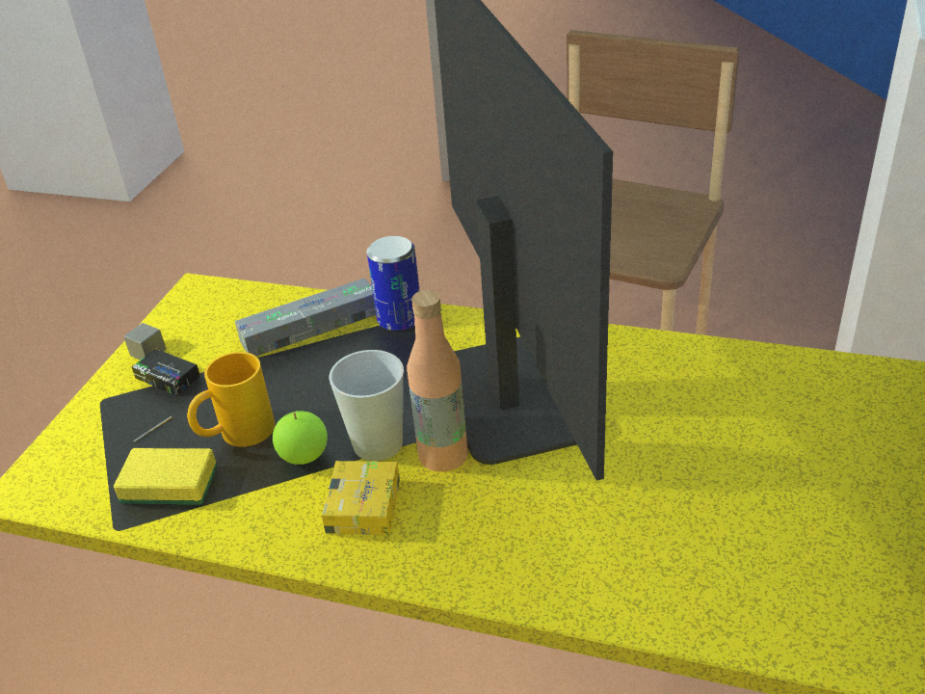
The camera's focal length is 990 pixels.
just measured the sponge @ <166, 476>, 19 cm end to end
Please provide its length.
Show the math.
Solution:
Actual size = 19.0 cm, as given
Answer: 19.0 cm
